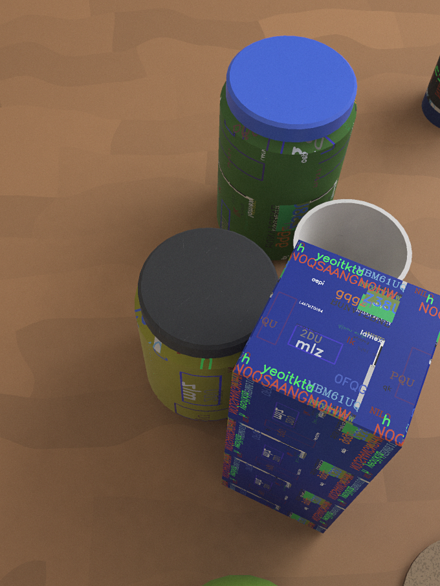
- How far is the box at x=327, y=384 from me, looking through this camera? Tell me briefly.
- Roughly 25.6 centimeters from the viewpoint.
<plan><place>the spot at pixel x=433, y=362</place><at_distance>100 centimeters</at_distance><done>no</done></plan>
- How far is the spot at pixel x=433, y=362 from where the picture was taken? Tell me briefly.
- Around 46.8 centimeters.
